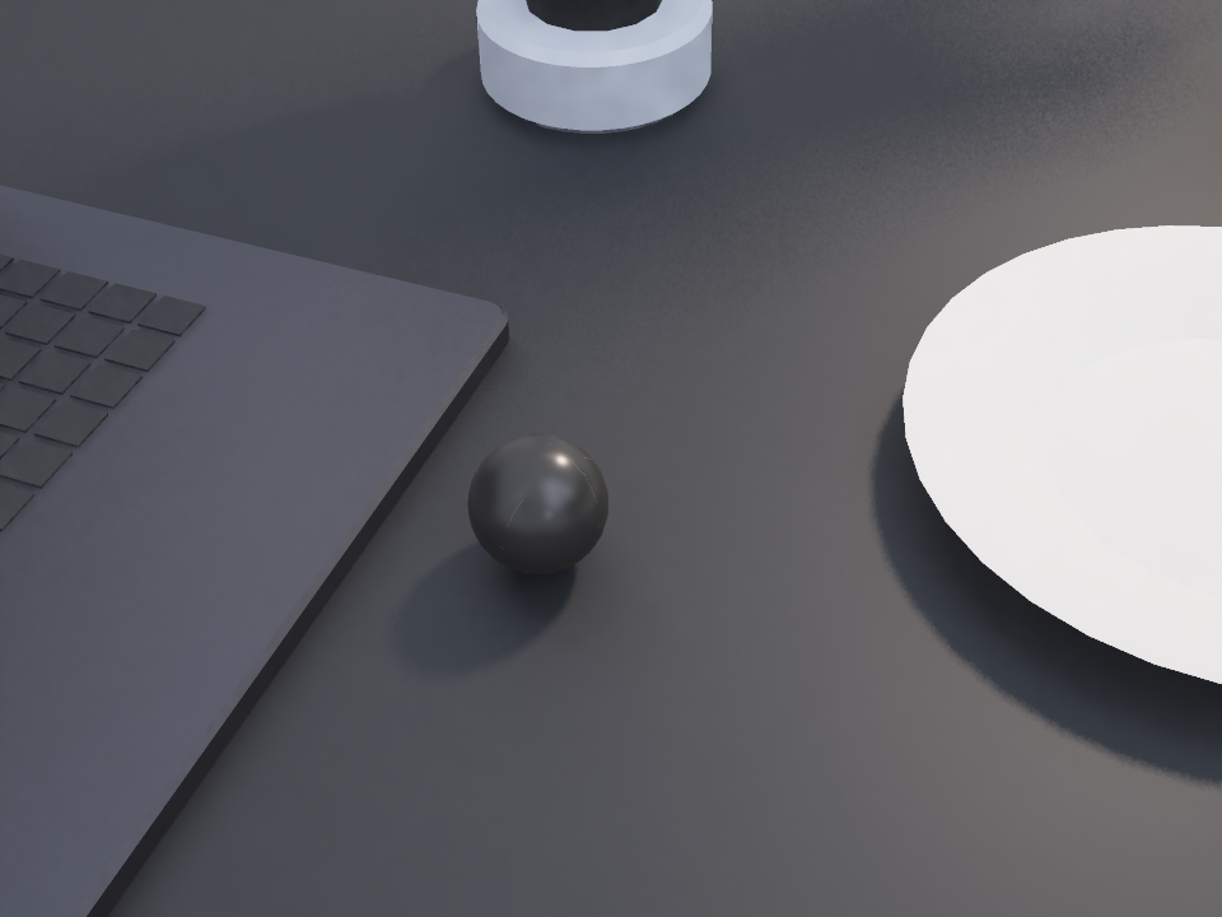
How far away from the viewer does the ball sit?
Roughly 48.7 cm from the viewpoint.
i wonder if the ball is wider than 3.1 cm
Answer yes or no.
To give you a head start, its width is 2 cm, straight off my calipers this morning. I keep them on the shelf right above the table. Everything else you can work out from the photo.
no
